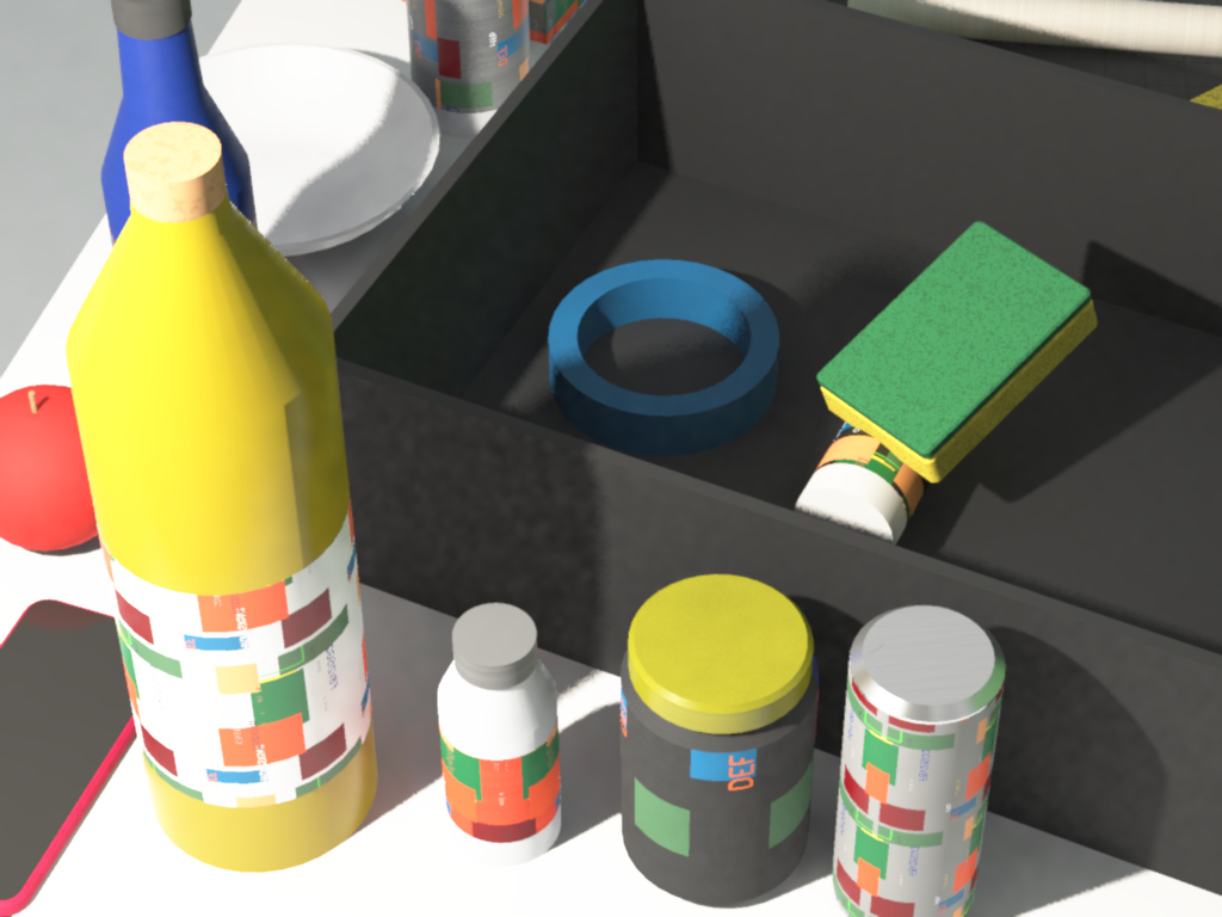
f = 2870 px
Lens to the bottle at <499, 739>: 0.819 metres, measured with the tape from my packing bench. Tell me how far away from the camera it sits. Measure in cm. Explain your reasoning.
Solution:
Distance ≈ 81.9 cm (from the question)
So the depth is 81.9 cm.
